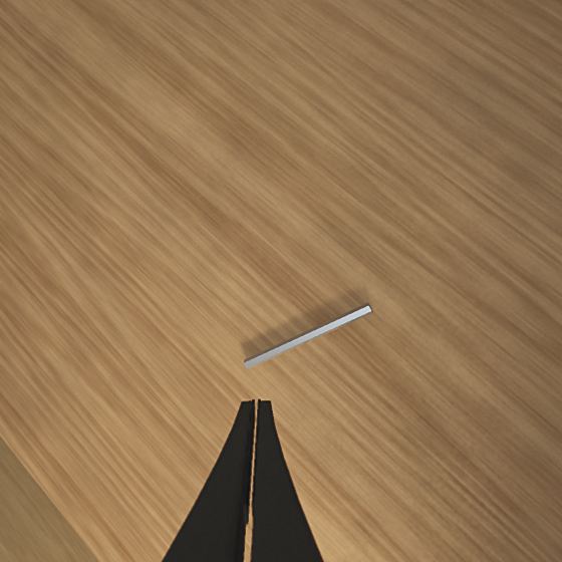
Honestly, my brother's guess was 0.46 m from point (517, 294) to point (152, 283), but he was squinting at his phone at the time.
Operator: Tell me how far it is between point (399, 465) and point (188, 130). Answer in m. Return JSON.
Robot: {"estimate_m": 0.239}
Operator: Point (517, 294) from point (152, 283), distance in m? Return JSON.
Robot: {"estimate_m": 0.217}
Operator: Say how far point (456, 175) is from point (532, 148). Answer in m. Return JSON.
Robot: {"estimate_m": 0.036}
